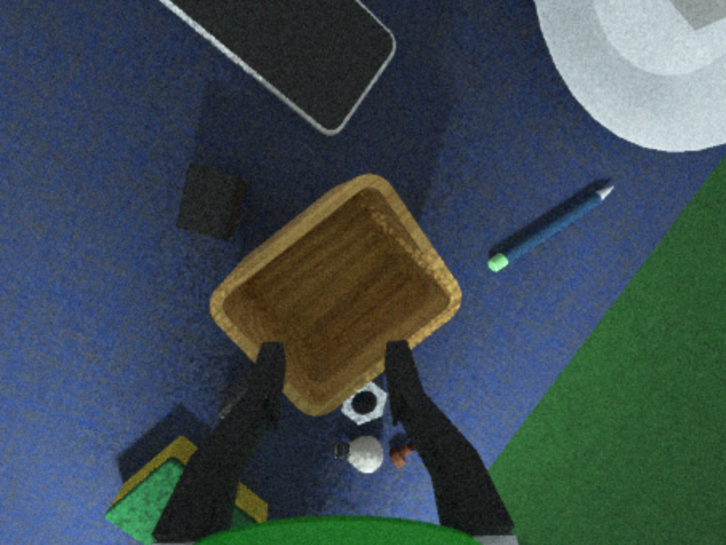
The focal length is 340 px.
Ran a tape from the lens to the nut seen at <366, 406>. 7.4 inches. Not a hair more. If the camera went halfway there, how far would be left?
3.7 inches
